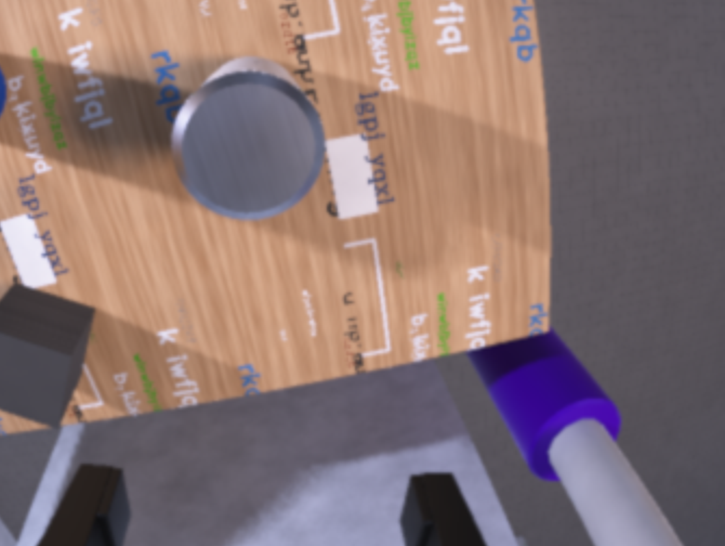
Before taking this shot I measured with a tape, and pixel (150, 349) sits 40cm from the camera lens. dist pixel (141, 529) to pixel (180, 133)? 73.5cm
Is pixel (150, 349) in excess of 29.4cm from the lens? yes
